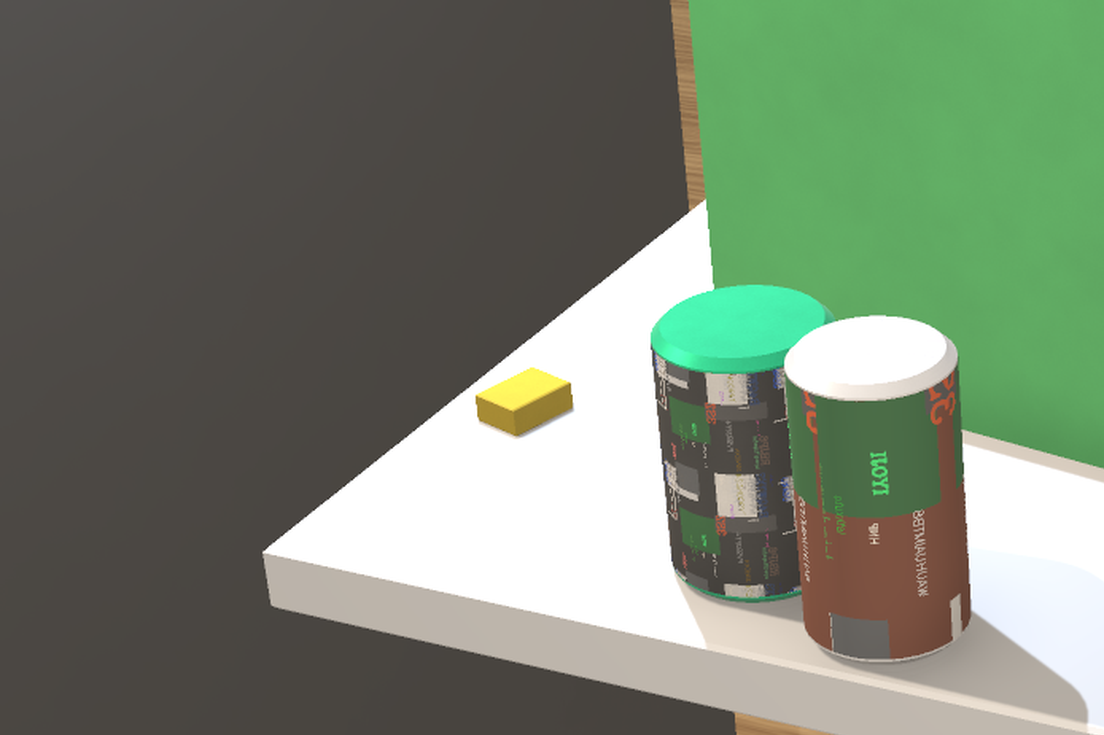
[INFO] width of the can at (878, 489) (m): 0.06
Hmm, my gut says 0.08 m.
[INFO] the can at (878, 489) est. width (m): 0.06
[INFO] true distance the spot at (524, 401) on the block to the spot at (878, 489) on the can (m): 0.28
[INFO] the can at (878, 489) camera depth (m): 1.22
